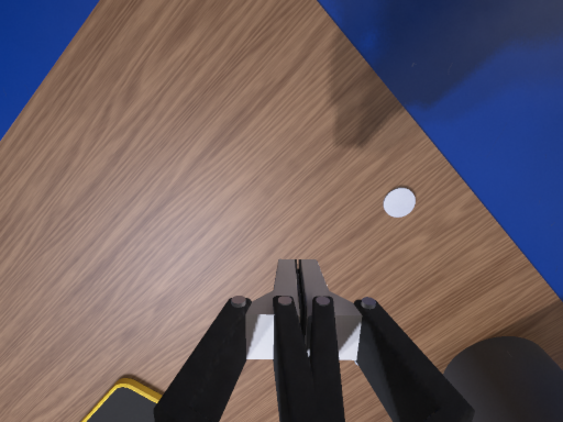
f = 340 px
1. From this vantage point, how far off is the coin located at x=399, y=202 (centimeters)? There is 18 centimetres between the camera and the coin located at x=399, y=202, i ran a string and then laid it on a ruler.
18 centimetres
